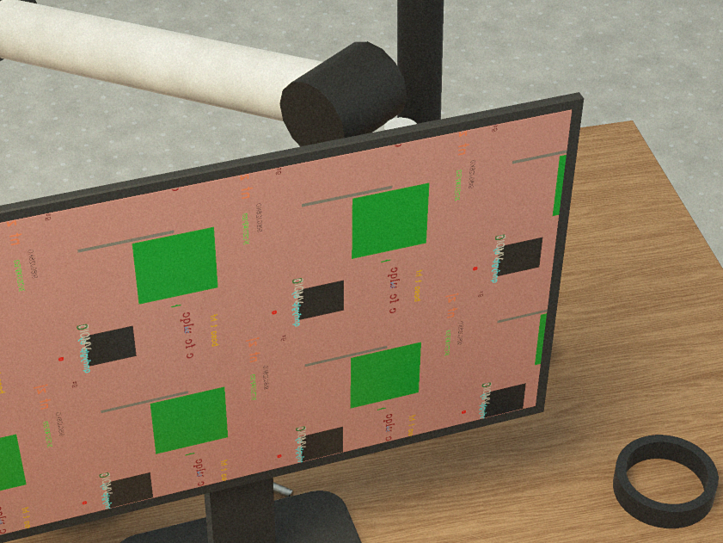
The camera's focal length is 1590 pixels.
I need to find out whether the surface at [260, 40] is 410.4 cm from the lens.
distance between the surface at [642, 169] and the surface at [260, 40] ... 179.6 cm
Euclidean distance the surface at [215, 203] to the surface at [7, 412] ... 23 cm
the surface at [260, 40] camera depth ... 352.8 cm
